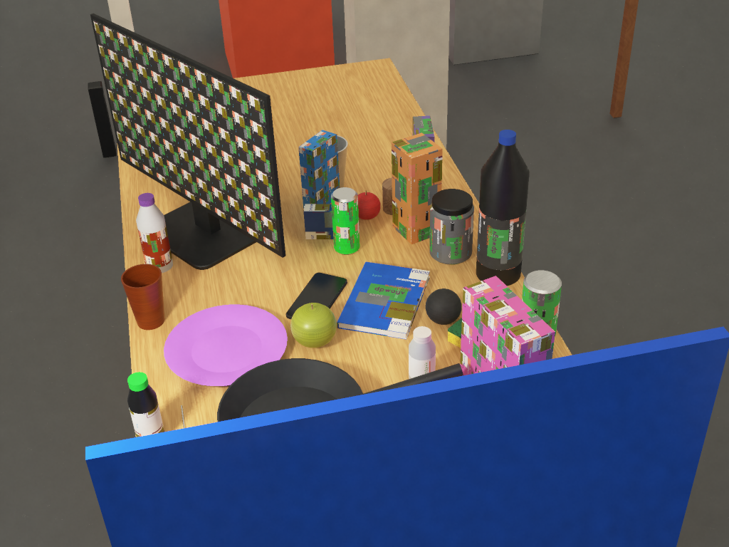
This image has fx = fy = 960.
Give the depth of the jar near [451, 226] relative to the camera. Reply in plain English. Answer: The range from the camera to the jar near [451, 226] is 1.87m.
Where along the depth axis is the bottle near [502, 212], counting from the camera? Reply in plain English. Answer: The bottle near [502, 212] is at a depth of 1.76m.
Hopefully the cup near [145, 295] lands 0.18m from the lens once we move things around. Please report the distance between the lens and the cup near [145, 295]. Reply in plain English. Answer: The camera sees the cup near [145, 295] at a depth of 1.74m.
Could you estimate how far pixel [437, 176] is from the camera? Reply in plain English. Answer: Relative to the camera, pixel [437, 176] sits at a depth of 1.92m.
